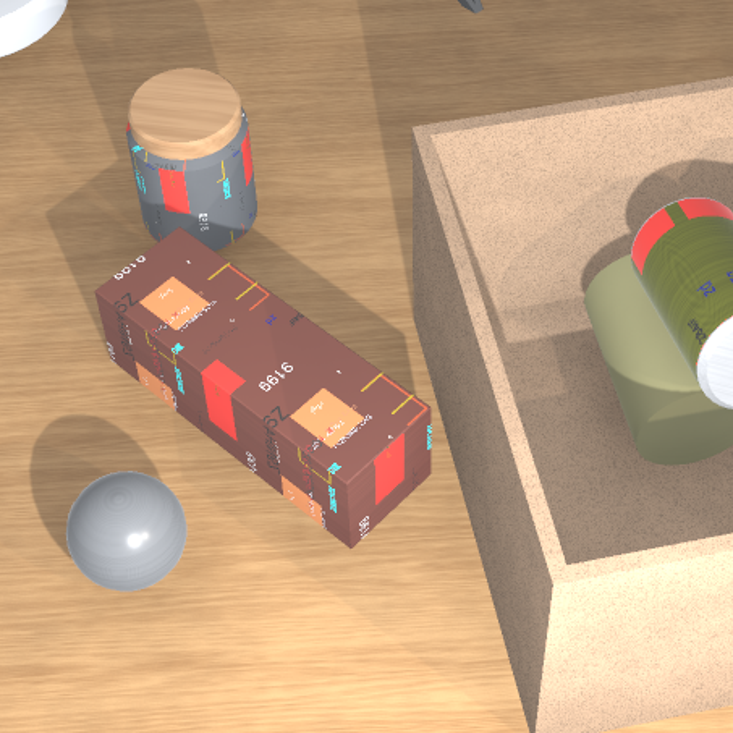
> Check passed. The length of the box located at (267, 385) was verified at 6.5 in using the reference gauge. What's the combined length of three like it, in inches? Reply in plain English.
It works out to 19.5 in.
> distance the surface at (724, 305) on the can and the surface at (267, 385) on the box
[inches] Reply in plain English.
The 3D distance between the surface at (724, 305) on the can and the surface at (267, 385) on the box comes to 7.8 in.
